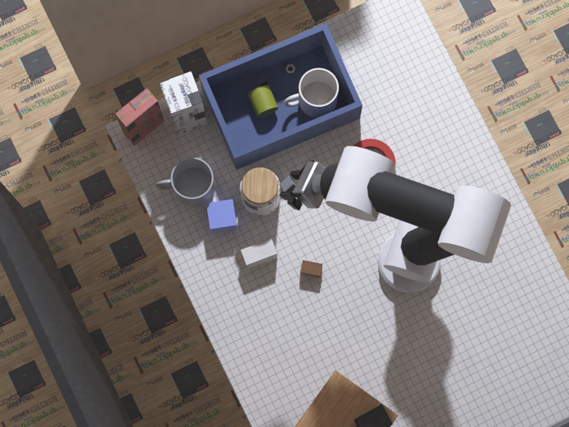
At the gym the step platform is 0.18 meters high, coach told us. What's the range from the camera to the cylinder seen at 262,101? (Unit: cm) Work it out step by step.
True size: about 4.9 cm
Edge pixels: (252, 105), (273, 96)
Size in the image = sqrt((273 - 252)^2 + (105 - 96)^2) = 23 px
Focal length: about 1620 px
Distance = focal length * true size / size in the image = 1620 * 4.9 / 23 = 345.1 cm
